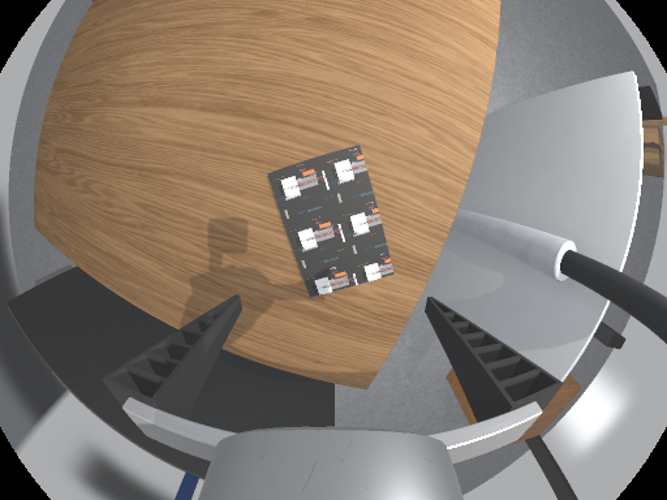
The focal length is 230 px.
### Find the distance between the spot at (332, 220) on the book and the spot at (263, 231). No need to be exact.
Approximately 10 centimeters.

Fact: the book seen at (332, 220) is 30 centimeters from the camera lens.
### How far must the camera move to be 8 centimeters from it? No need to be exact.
22 centimeters.

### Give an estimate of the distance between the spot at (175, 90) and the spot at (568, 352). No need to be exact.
Approximately 85 centimeters.

